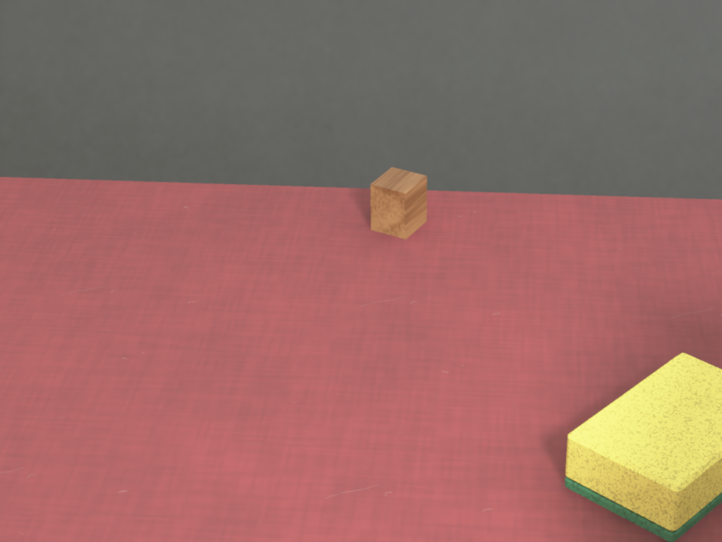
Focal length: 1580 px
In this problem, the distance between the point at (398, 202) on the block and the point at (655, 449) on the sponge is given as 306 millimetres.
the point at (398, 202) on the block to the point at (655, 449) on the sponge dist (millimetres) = 306
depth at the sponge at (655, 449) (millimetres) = 781
